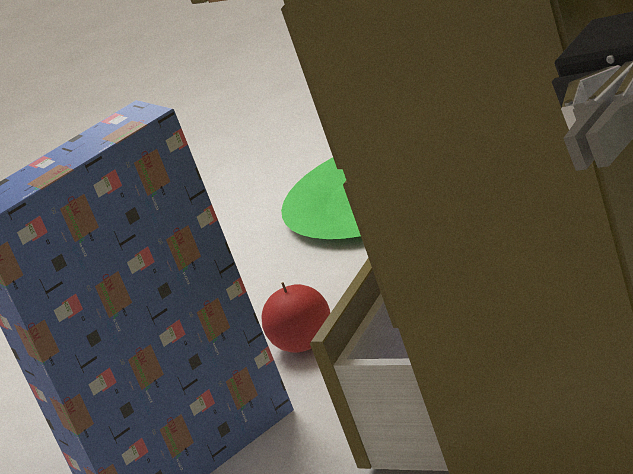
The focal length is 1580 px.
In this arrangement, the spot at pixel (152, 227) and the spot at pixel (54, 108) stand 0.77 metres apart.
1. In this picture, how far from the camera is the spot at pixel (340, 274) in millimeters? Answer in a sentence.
Seen from the camera, the spot at pixel (340, 274) lies at a depth of 1159 mm.
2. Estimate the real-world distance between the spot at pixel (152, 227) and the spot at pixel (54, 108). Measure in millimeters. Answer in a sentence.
Taking depth into account, the spot at pixel (152, 227) and the spot at pixel (54, 108) are 770 mm apart.
